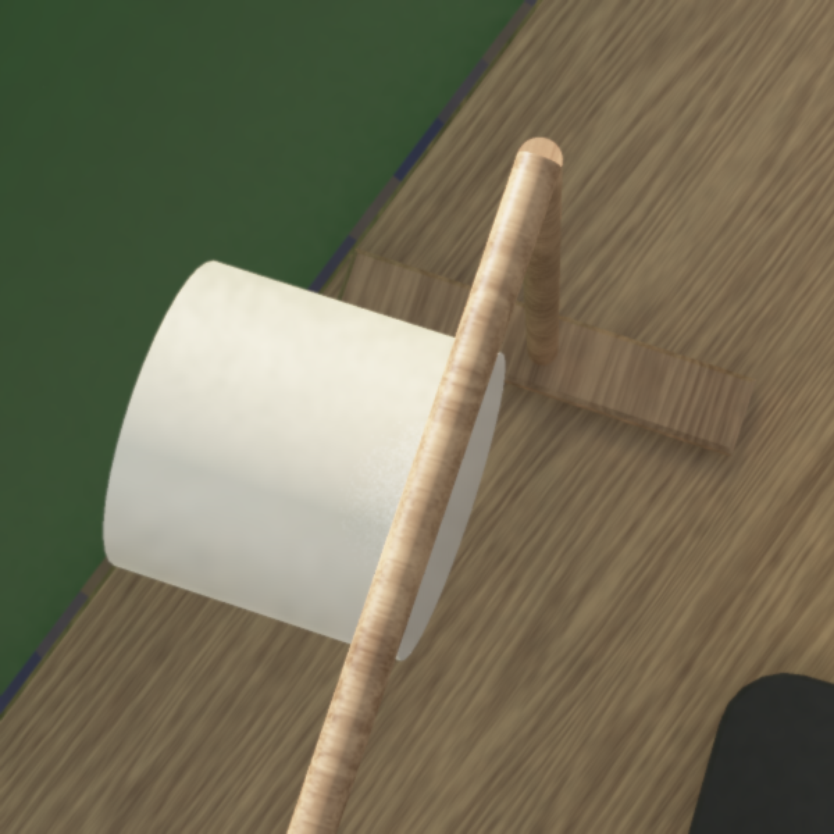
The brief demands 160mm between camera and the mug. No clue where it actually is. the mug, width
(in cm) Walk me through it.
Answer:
Depth ≈ 73.7 cm
Endpoints: (131, 400), (402, 491)
Size in the image = √((402 - 131)² + (491 - 400)²) = 286 px
Focal length ≈ 2810 px
Real size = depth × size in the image / focal length = 73.7 × 286 / 2810 = 7.5 cm
